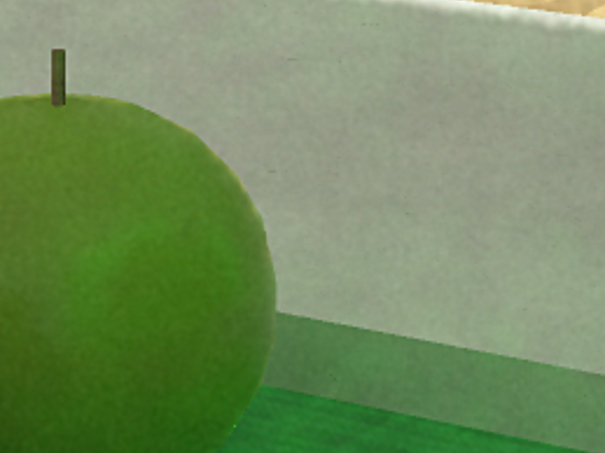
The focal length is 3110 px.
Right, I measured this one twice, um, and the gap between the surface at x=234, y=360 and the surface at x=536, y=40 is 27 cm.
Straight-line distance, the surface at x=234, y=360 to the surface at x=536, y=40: 27 cm.
